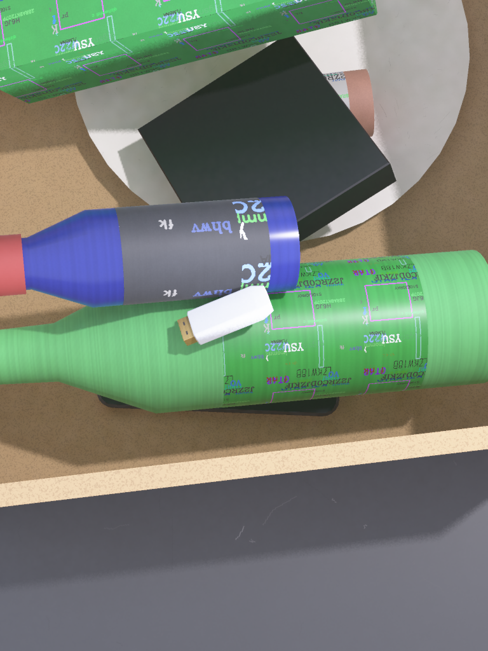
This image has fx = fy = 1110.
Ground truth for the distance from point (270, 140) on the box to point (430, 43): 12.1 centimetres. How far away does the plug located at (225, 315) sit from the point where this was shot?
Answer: 43.7 centimetres
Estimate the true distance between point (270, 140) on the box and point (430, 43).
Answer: 12.1 centimetres
